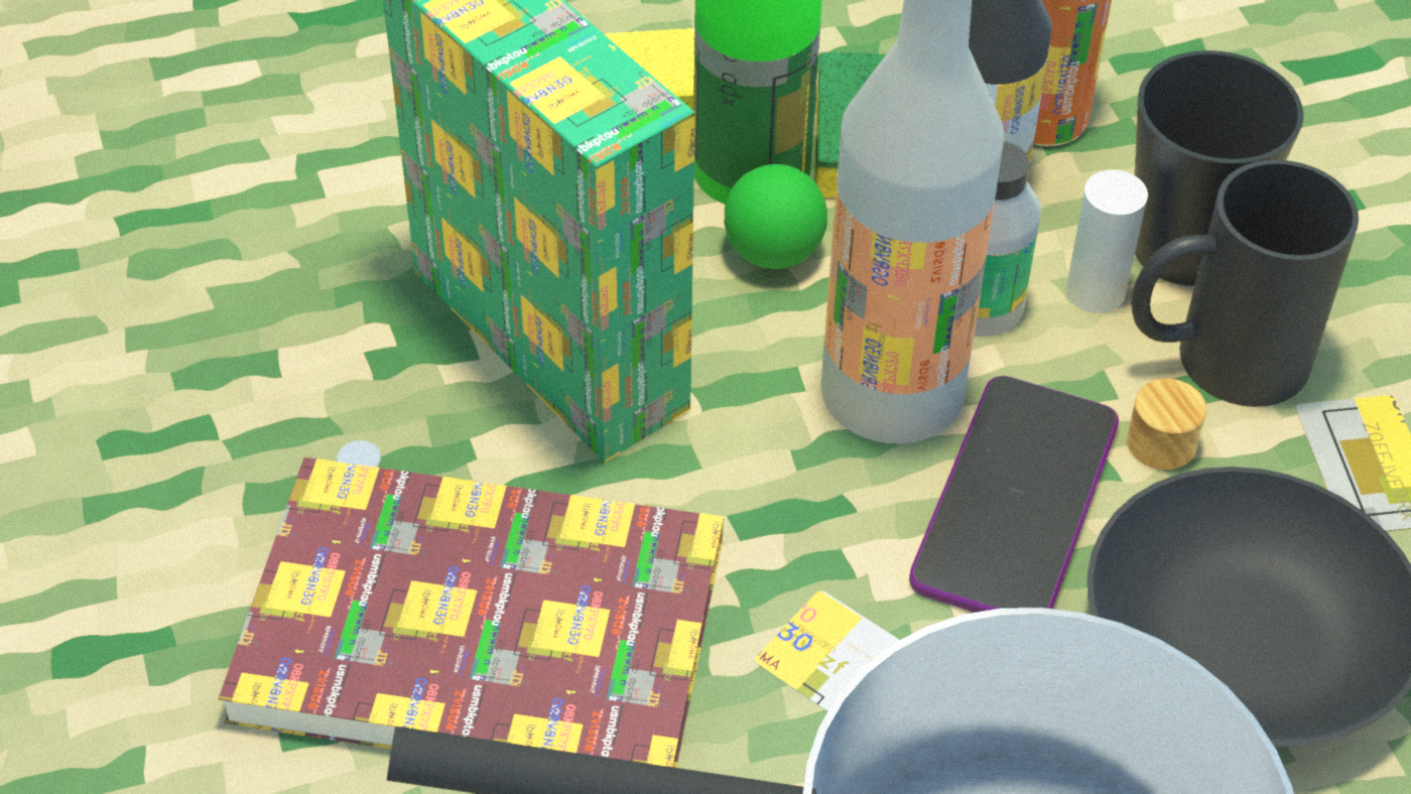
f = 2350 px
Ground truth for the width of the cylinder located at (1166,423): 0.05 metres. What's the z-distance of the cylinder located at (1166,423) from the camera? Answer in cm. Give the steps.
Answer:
Actual size = 5.0 cm (your figure)
Endpoints: (1131, 415), (1200, 432)
Apparent size = √((1200 - 1131)² + (432 - 415)²) = 71 px
Distance from the camera = focal length · actual size / apparent size = 2350 · 5.0 / 71 = 165.5 cm
